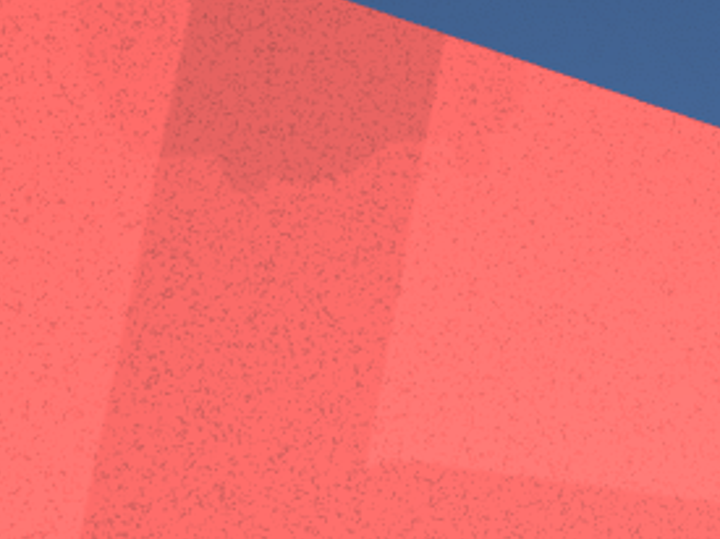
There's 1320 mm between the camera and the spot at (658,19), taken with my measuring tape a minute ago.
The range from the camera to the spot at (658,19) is 1320 mm.
